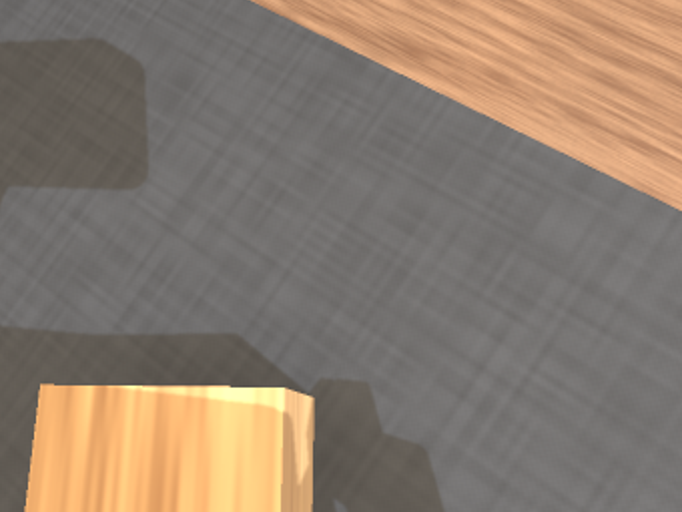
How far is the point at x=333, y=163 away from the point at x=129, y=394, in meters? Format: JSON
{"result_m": 0.063}

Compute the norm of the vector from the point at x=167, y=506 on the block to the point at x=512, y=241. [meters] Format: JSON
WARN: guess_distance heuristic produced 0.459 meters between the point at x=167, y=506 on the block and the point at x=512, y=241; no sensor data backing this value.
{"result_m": 0.078}

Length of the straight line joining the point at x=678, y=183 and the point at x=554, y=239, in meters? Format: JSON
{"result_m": 0.025}

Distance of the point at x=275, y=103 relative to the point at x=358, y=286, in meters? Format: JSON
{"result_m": 0.046}

